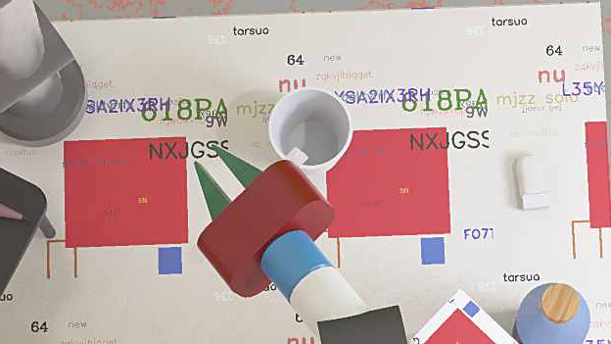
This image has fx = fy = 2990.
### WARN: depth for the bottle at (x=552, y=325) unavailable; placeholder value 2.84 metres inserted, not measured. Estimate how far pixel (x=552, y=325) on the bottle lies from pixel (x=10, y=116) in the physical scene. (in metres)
about 0.53 metres

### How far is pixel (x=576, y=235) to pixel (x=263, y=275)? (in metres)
about 0.4 metres

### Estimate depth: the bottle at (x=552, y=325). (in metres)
about 2.39 metres

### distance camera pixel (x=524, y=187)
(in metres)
about 2.6 metres

